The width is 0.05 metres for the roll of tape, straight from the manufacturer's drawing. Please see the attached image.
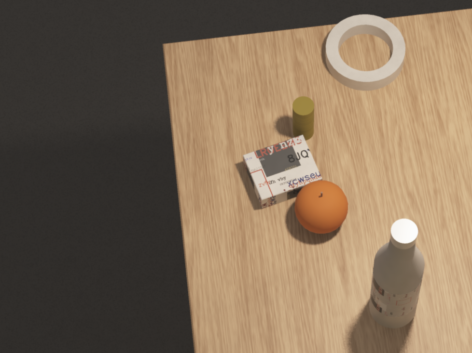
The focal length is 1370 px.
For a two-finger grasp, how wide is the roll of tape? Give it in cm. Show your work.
Real size = 5.0 cm (as stated)
Answer: 5.0 cm
